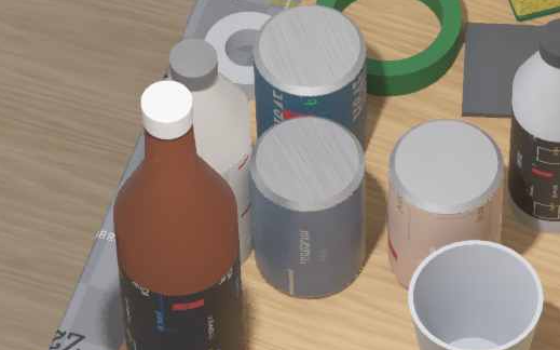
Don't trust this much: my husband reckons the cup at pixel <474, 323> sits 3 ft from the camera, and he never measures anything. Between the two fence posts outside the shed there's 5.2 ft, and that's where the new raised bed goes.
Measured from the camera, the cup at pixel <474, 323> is 8 ft away.
